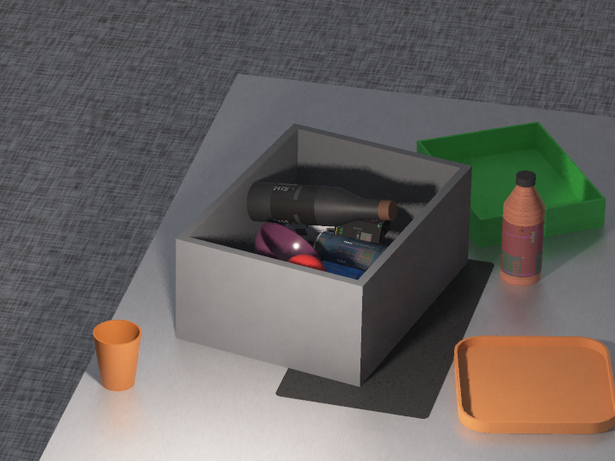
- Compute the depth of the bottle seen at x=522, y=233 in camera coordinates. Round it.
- roughly 528 cm
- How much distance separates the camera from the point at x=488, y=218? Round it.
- roughly 541 cm
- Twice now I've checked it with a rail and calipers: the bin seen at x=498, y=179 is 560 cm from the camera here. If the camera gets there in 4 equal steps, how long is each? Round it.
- 140 cm
